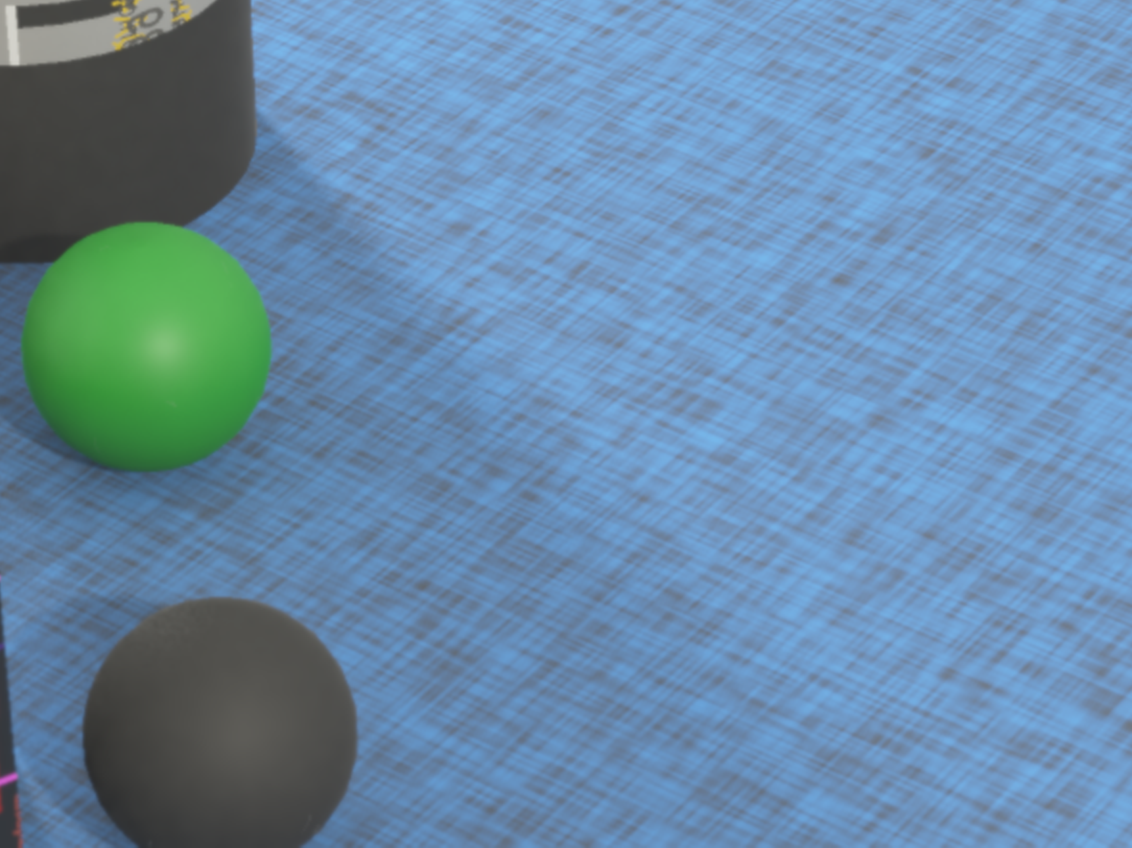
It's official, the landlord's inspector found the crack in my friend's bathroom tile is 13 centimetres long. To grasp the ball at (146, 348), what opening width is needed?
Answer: roughly 3.9 centimetres
